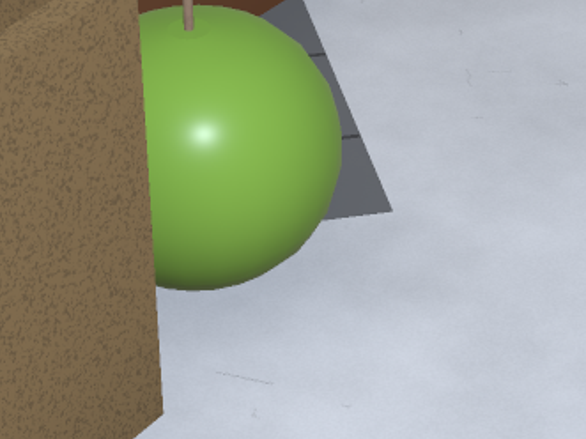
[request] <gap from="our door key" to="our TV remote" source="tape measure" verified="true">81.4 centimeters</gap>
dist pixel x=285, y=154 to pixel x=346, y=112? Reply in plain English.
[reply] roughly 11.1 centimeters
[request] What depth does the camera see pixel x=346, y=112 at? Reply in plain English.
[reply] 71.5 centimeters or so.
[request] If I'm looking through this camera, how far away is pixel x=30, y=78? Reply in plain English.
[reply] That's 51.4 centimeters.
